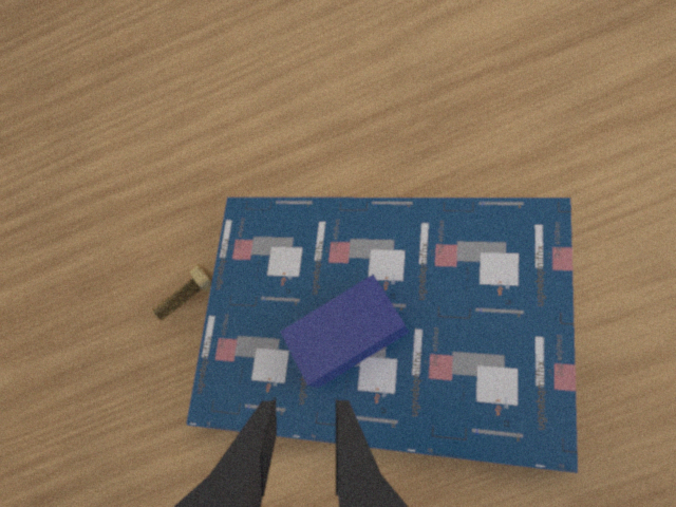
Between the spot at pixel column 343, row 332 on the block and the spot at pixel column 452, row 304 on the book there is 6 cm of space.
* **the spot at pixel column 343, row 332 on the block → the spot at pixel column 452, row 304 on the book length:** 6 cm
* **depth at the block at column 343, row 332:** 27 cm
